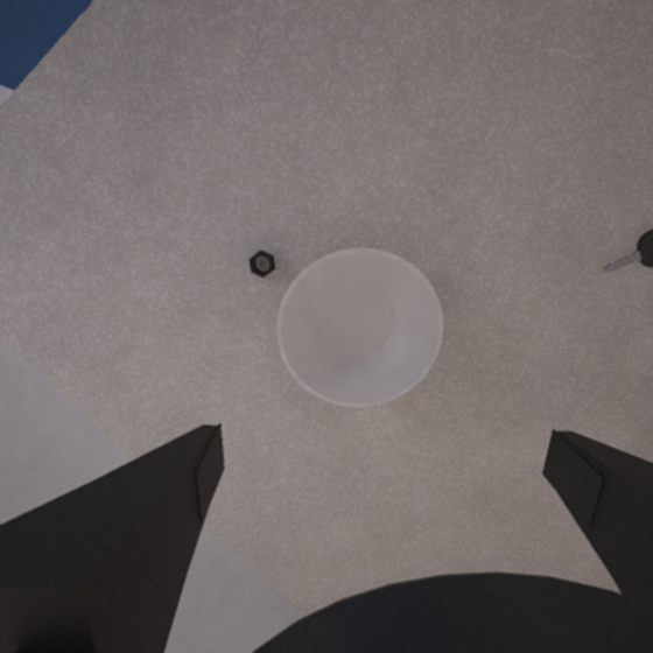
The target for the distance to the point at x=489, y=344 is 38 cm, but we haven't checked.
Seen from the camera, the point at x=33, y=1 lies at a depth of 46 cm.
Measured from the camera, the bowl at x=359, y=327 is 26 cm away.
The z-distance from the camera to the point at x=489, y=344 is 27 cm.
